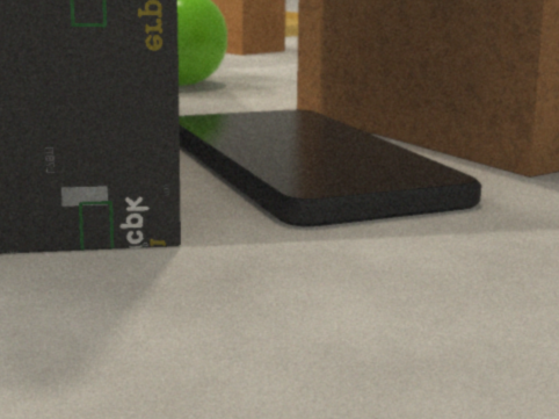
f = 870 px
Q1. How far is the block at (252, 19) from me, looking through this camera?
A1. around 658 mm

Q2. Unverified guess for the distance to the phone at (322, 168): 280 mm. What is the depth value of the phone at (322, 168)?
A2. around 279 mm

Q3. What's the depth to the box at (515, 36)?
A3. around 299 mm

